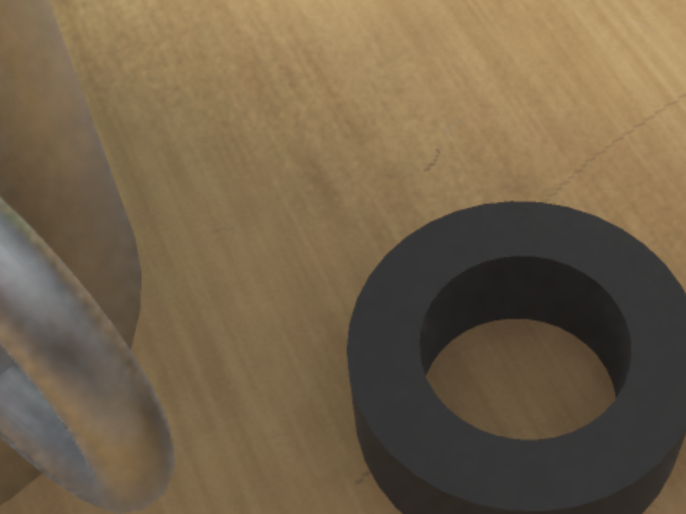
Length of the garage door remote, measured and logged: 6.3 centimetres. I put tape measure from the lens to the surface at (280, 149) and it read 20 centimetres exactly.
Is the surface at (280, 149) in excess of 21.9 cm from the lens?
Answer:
no
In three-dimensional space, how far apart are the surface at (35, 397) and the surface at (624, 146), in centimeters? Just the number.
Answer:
10.1
